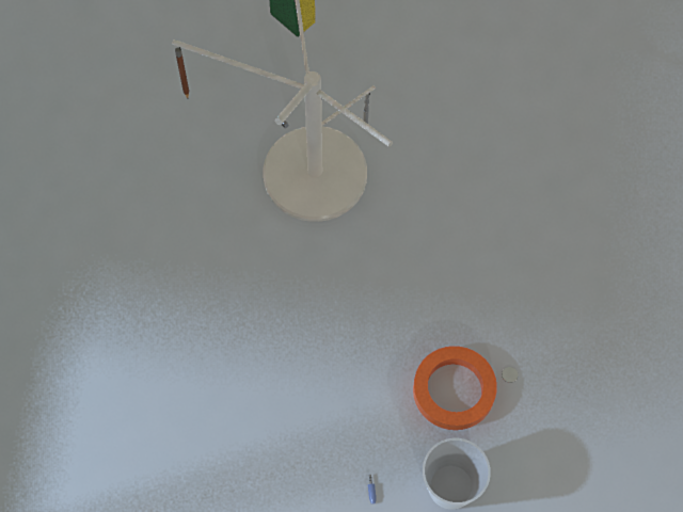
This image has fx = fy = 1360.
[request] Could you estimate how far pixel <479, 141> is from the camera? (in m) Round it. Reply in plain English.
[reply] About 2 m.
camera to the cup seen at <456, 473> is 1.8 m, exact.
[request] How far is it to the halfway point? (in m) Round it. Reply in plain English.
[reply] Going by the figure you gave, it's 0.9 m.
